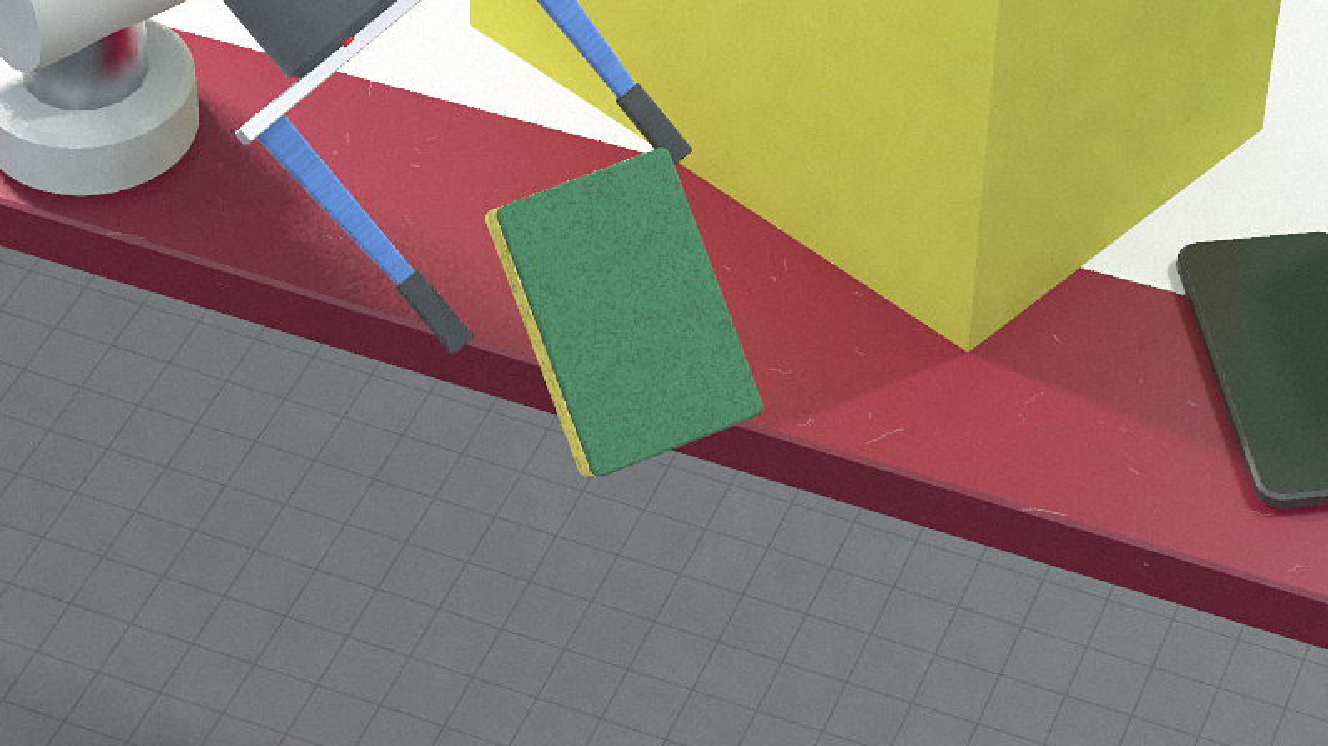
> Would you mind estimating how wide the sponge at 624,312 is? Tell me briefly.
Around 7 centimetres across.
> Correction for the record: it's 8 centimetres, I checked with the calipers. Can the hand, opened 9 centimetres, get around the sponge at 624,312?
Yes.
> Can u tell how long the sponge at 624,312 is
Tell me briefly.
12 centimetres end to end.
